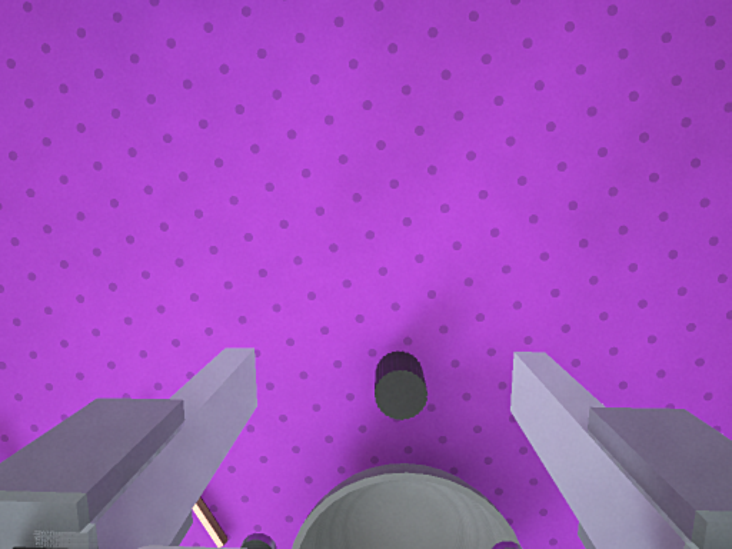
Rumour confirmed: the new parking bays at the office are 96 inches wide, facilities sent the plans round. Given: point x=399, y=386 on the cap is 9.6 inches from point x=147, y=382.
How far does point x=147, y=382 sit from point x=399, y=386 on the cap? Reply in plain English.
9.6 inches

